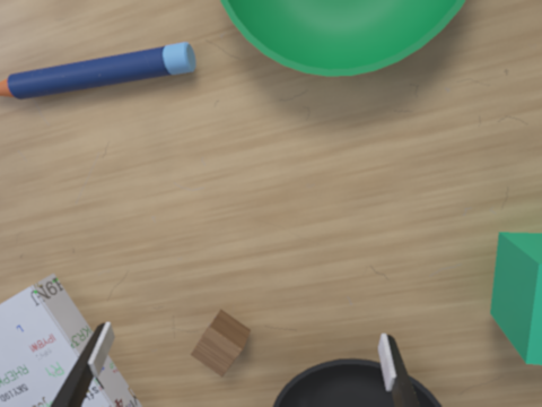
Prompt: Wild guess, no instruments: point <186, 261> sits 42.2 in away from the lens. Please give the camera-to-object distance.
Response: Maybe 9.9 in.

